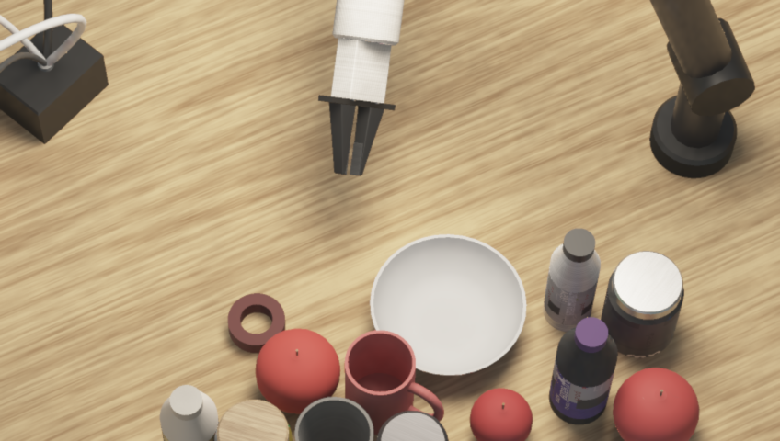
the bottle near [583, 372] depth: 2.21 meters
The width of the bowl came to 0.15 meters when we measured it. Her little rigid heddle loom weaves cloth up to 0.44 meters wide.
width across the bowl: 0.15 meters
